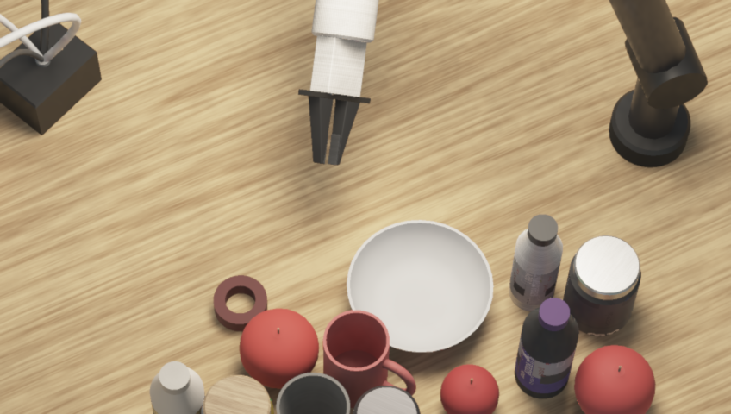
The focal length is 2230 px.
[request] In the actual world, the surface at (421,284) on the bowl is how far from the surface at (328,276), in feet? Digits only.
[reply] 0.3
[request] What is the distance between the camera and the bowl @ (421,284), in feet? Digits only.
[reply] 7.7
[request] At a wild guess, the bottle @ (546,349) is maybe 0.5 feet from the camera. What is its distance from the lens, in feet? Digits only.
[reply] 7.2
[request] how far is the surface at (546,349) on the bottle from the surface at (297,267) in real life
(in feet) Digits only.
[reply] 1
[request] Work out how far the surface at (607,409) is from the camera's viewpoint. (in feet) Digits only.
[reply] 7.3
